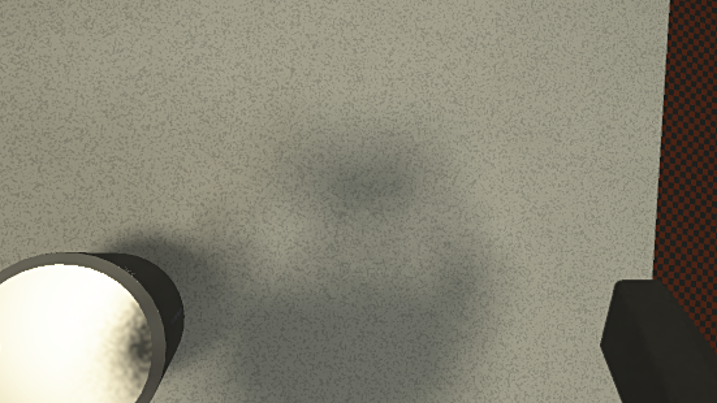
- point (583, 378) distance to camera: 15.4 in.
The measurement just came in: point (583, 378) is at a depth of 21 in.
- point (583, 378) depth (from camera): 21 in.
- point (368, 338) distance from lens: 19.9 in.
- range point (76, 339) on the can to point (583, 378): 14.9 in.
